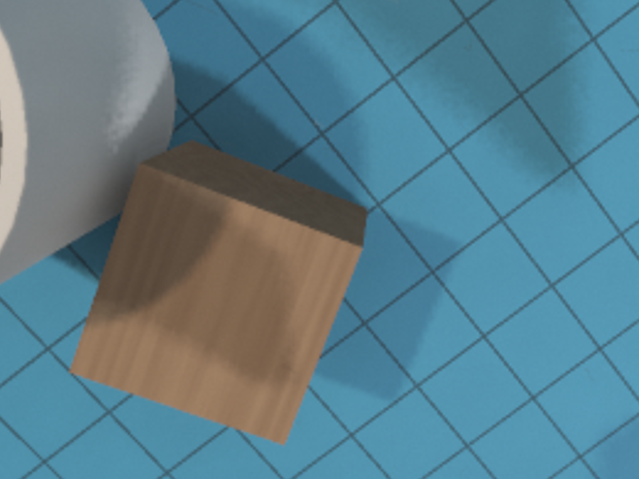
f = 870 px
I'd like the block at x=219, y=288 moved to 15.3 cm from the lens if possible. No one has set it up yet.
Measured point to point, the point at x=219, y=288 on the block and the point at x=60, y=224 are 3 cm apart.
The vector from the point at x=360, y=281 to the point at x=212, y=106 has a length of 5 cm.
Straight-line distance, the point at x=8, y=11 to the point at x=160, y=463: 12.5 cm.
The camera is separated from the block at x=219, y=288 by 16.1 cm.
